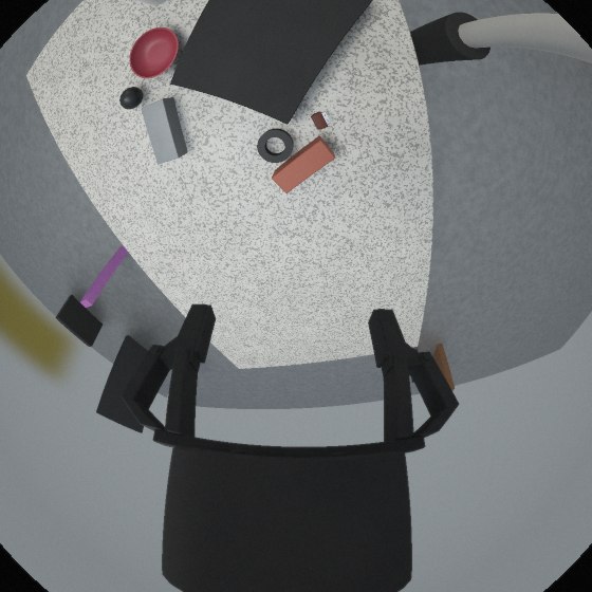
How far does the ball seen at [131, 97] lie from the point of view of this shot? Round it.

0.23 metres.

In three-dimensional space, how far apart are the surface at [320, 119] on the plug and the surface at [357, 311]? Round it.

0.49 metres.

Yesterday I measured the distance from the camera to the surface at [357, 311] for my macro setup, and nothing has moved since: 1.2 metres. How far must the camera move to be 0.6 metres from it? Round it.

0.6 metres.

